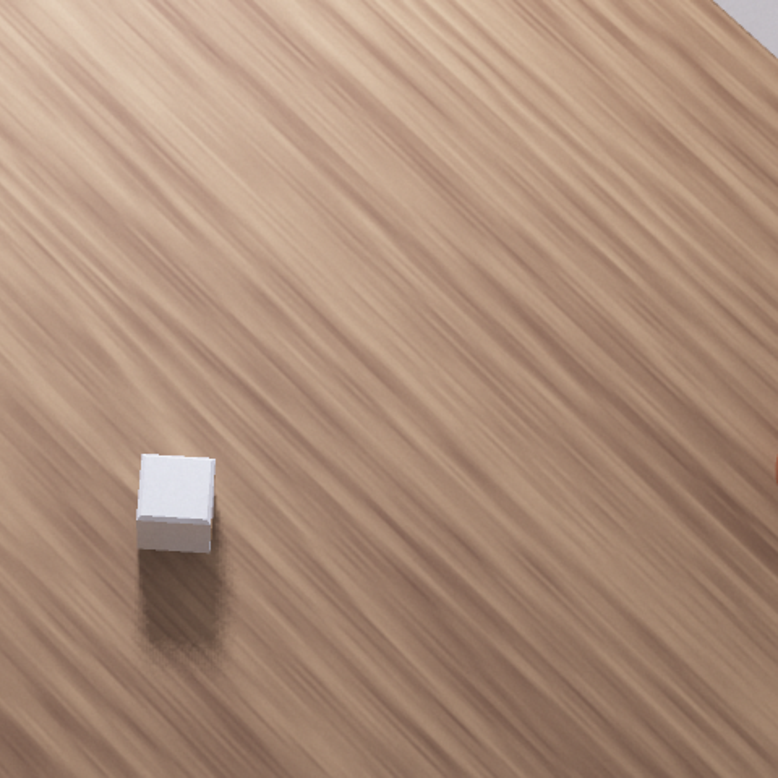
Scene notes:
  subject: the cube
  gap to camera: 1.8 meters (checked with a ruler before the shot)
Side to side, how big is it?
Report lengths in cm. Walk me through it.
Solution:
Distance = 180.0 cm (given)
Edges: (137, 501), (213, 506)
Apparent size = √((213 - 137)² + (506 - 501)²) = 76 px
Focal length ≈ 4530 px
Real size = distance · apparent size / focal length = 180.0 · 76 / 4530 = 3.0 cm
